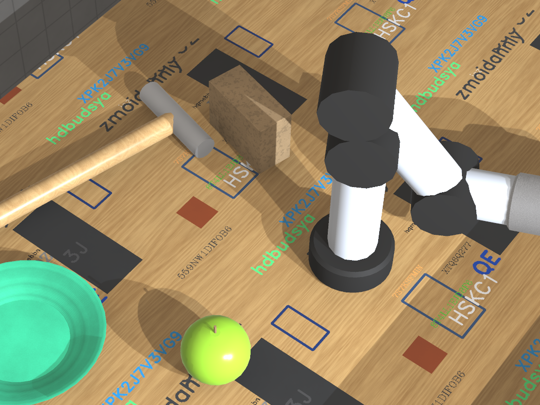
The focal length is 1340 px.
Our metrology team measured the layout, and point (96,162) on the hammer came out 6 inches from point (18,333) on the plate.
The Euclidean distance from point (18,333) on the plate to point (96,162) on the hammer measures 6 inches.
